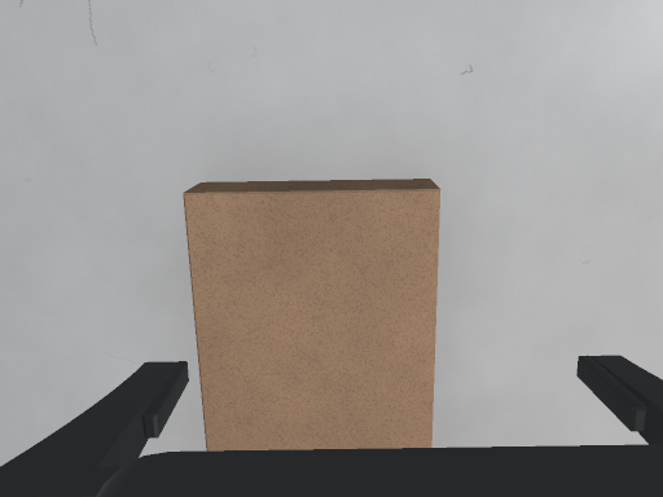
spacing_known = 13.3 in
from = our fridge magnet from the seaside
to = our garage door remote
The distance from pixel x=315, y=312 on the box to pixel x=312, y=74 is 3.8 in.
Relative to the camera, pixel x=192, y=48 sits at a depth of 8.7 in.
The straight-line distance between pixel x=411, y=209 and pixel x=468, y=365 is 3.6 in.
